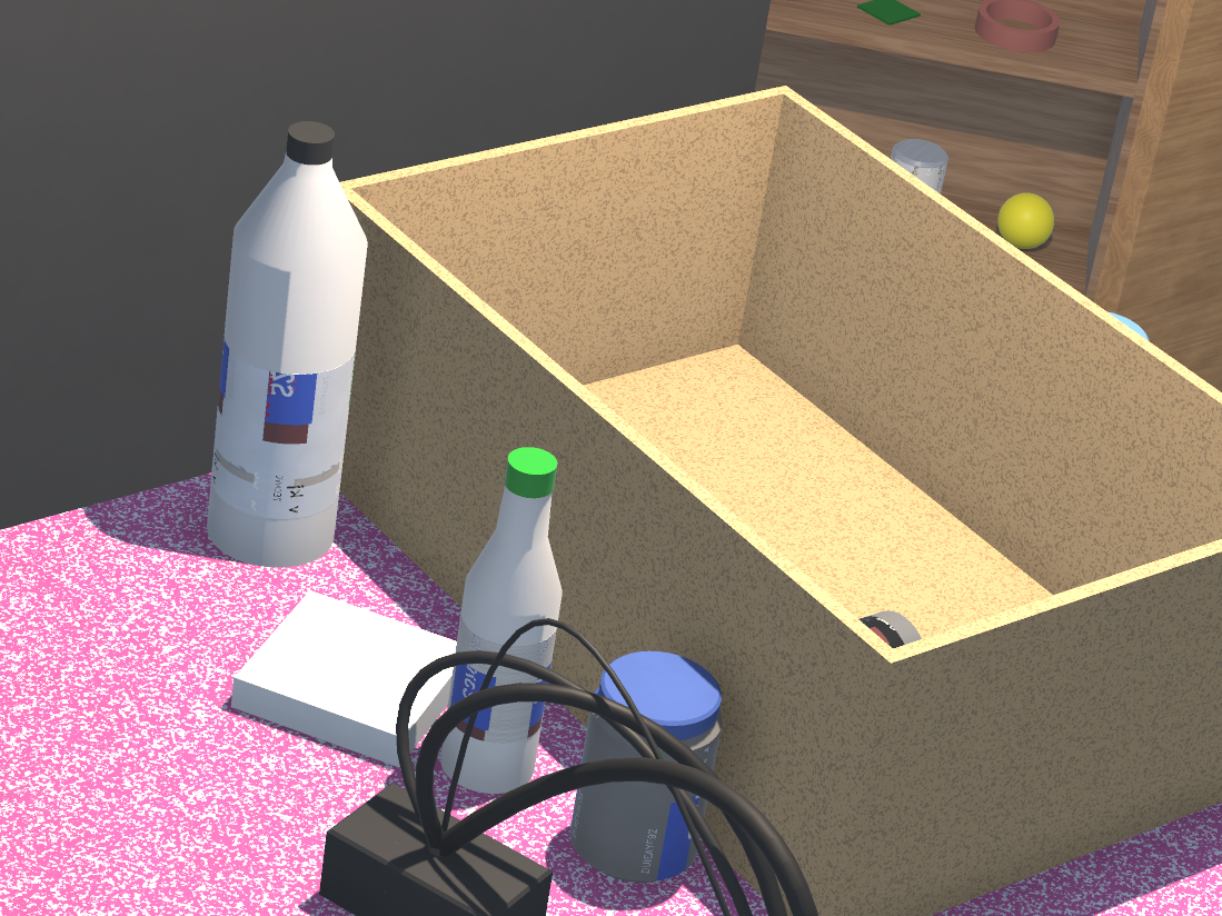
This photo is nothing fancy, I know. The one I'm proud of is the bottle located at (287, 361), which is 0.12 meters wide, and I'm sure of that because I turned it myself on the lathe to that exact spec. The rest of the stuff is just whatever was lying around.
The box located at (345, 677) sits 3.08 meters from the camera.
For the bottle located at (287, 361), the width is 0.12 meters.
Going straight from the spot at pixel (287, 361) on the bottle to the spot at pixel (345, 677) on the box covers 0.29 meters.
